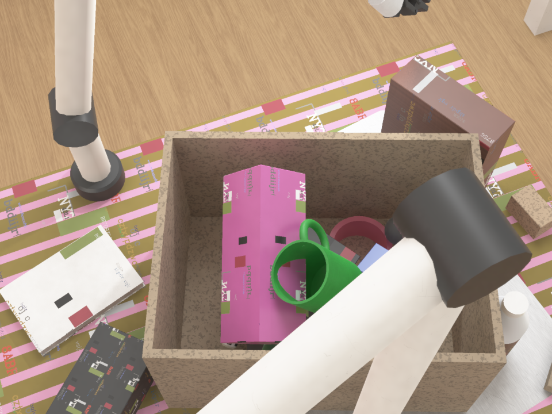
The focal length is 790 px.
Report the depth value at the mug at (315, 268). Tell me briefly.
0.969m or so.
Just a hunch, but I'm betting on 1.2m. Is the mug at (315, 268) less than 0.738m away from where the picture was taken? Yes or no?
no
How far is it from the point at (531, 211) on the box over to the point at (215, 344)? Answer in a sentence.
It's about 0.496m.
